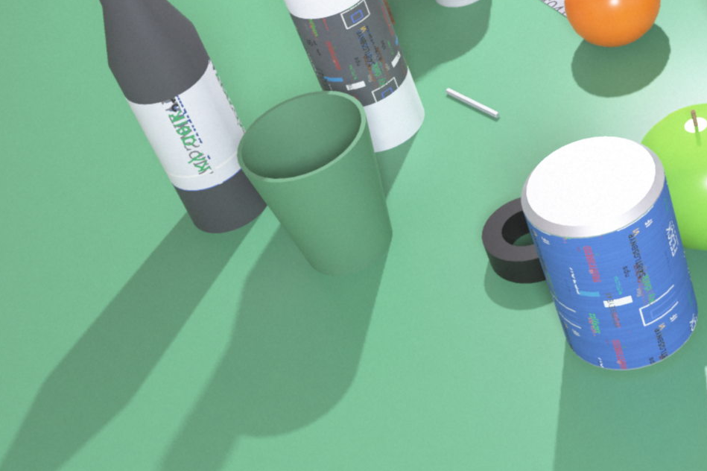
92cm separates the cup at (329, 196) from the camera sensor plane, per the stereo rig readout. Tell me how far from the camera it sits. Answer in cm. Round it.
That's 92cm.
